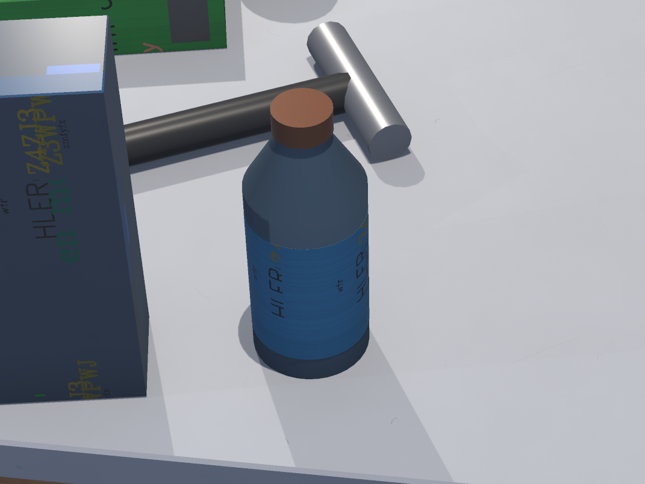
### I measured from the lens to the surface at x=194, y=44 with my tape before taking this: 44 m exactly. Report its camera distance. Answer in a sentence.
About 43.6 inches, going by the photo. Is 44 m a typo?

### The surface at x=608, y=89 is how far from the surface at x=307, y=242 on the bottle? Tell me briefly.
approx 12.4 inches

